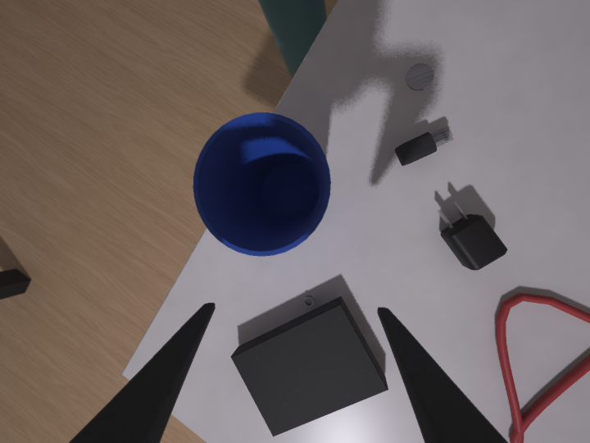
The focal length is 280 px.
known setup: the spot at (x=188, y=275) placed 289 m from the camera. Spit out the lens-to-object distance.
Roughly 289 millimeters. The 289 m figure must have the wrong number or unit.

